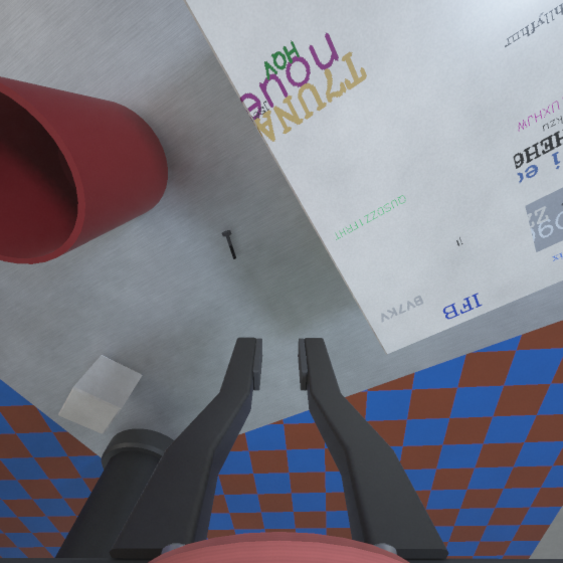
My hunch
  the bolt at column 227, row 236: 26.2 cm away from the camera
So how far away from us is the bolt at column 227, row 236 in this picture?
22.1 cm
